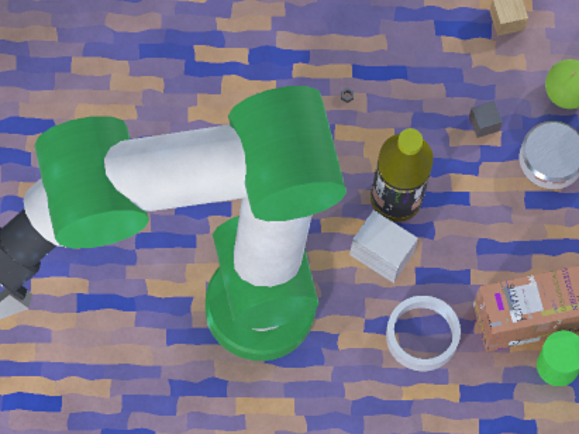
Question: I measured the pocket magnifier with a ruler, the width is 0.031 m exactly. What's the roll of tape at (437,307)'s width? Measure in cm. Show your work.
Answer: Depth: about 350.8 cm
Edges: (386, 333), (459, 333)
Size in pixels = 459 - 386 = 73 px
Focal length: about 2790 px
Actual size = depth * size in pixels / focal length = 350.8 * 73 / 2790 = 9.2 cm
